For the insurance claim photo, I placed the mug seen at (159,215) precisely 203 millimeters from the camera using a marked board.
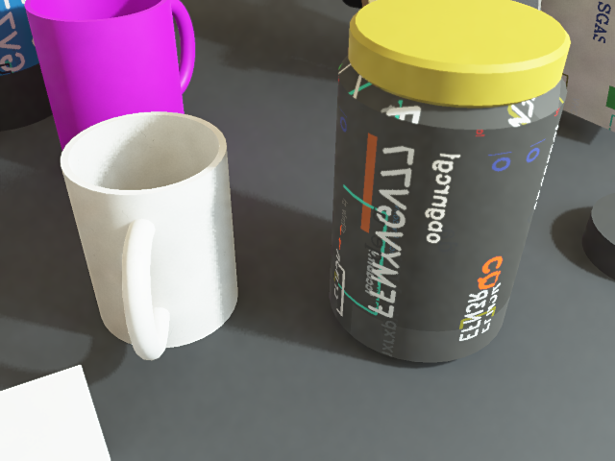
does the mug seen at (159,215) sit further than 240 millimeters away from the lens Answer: No.
